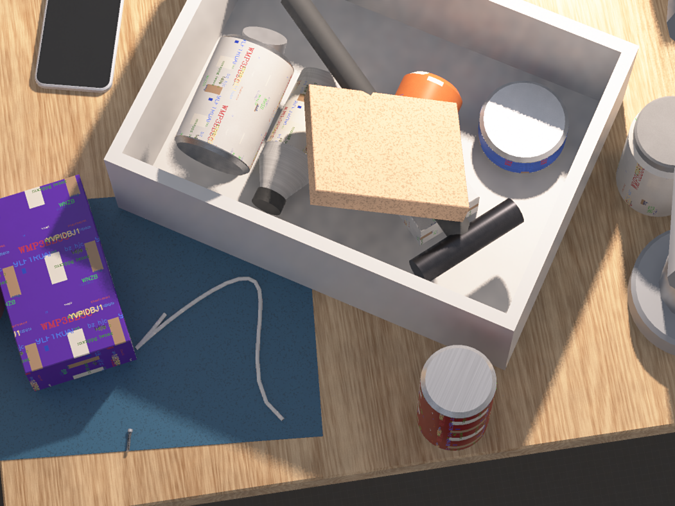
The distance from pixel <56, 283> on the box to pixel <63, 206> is 0.08 meters.
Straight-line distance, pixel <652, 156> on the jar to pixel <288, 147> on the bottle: 0.34 meters.
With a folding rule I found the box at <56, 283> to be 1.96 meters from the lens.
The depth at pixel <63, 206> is 1.99 meters.
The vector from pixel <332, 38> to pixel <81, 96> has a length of 0.28 meters.
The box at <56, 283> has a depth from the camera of 1.96 meters.
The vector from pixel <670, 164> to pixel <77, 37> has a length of 0.62 meters.
